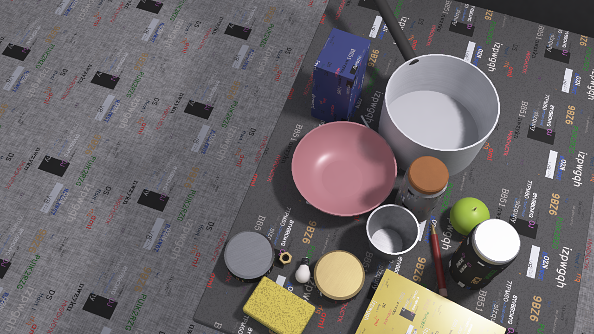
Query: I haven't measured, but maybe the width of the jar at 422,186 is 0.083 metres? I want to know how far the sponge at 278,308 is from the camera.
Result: 0.968 metres
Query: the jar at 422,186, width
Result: 0.066 metres
